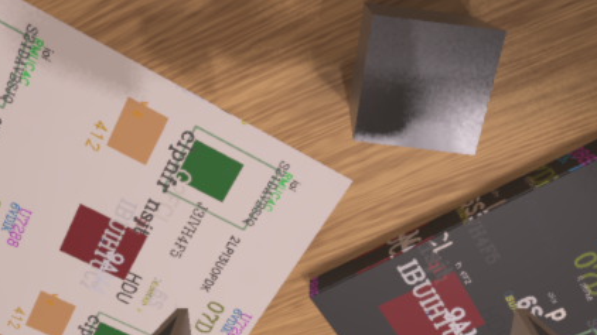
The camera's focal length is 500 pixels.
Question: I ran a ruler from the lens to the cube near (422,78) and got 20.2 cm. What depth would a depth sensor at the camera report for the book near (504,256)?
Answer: That's 27.7 cm.

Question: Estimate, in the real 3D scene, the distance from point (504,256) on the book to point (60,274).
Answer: 27 cm

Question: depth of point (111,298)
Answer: 32.4 cm from the camera.

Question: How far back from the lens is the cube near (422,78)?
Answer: 20.2 cm.

